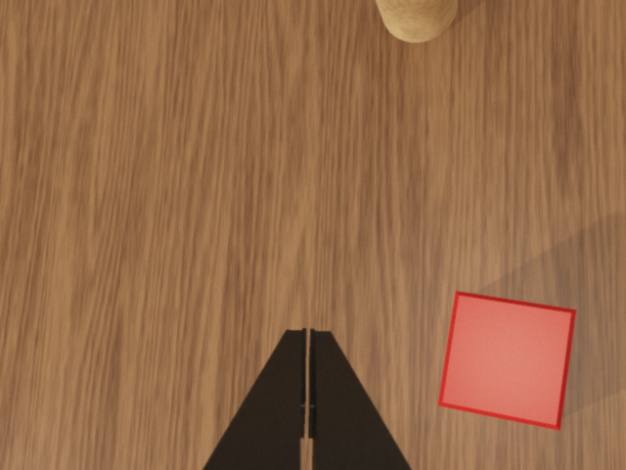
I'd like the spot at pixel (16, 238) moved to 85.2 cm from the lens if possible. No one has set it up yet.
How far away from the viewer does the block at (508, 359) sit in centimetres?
around 23.5 cm
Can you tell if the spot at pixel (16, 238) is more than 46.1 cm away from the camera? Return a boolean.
false
